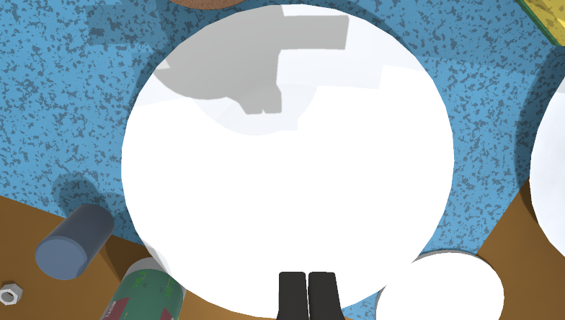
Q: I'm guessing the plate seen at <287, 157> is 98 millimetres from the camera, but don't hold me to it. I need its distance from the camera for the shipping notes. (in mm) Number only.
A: 255
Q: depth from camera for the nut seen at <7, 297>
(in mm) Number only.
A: 277
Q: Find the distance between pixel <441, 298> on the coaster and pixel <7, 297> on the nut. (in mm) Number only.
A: 324
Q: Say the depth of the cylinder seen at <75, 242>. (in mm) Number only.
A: 218
